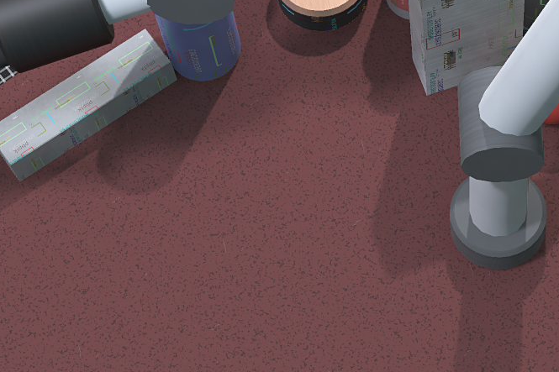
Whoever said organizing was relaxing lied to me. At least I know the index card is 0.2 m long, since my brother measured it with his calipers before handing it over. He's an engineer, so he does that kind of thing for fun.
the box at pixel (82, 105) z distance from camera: 1.5 m
